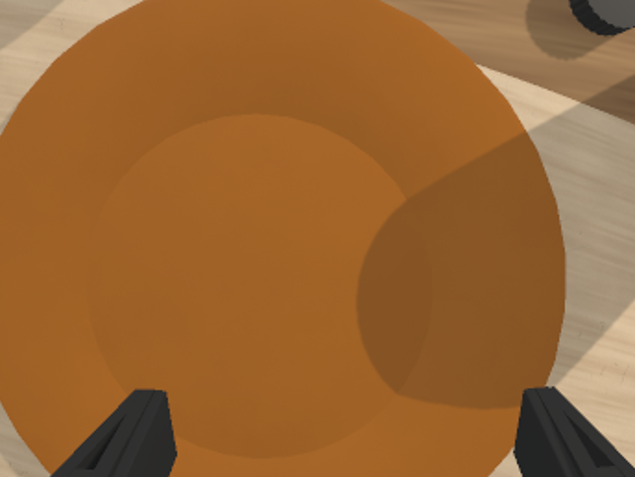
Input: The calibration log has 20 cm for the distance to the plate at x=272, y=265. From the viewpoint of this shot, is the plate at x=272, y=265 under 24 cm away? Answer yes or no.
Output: Yes.
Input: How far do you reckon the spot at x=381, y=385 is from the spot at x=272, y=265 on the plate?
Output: Roughly 5.5 cm.
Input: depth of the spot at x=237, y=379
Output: Roughly 20.5 cm.
